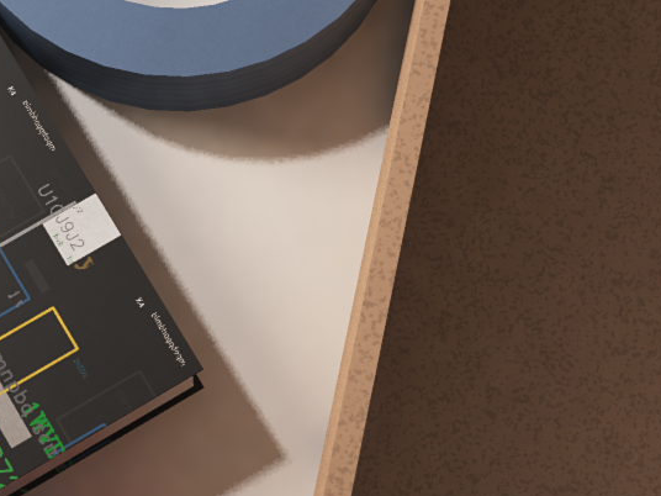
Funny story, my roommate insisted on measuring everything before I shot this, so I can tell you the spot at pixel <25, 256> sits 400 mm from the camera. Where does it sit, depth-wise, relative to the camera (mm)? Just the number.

400

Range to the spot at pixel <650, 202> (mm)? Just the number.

432

